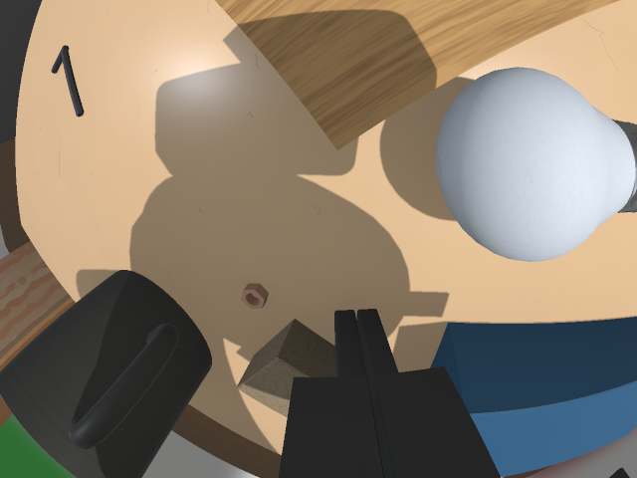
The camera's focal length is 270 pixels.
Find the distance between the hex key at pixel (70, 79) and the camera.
around 3.2 in
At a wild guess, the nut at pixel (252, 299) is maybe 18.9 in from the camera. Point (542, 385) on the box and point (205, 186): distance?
around 5.6 in
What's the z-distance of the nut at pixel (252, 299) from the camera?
around 4.3 in
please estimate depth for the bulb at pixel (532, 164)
around 1.2 in
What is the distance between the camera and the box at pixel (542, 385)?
around 2.3 in
